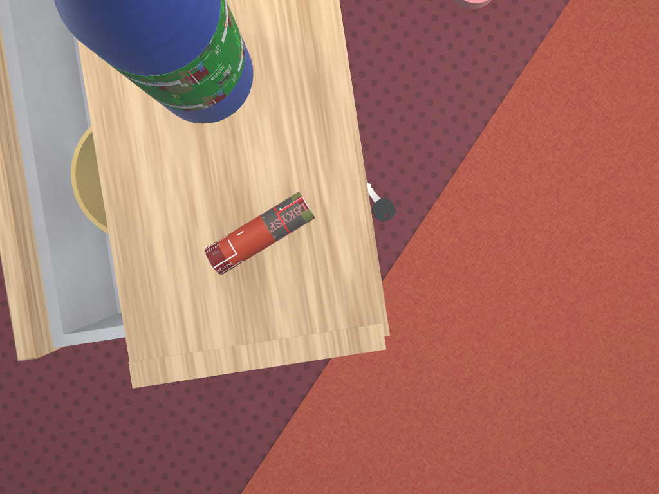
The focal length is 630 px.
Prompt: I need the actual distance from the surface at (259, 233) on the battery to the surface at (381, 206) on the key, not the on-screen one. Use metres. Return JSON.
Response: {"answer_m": 0.362}

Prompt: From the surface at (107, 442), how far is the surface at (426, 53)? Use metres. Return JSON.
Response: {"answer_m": 0.57}

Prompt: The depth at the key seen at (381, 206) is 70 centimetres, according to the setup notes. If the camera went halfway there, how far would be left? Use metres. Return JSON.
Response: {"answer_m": 0.35}

